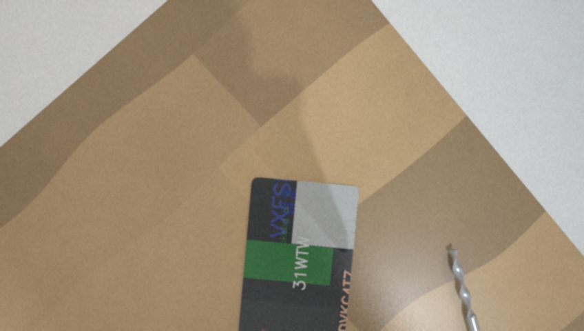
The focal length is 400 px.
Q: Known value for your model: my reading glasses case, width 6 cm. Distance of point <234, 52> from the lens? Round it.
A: That's 20 cm.
